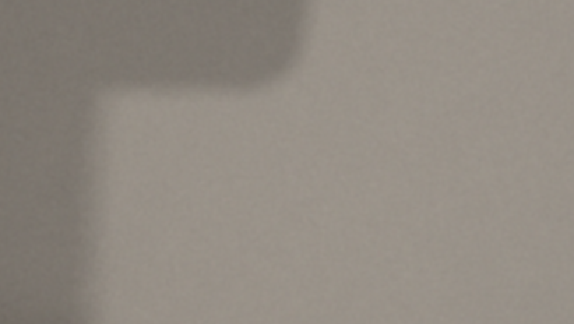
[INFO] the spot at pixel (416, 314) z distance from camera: 95 mm
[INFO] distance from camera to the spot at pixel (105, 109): 81 mm
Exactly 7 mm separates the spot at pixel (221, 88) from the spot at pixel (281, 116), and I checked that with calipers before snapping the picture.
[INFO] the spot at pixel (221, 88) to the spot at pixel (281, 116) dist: 7 mm
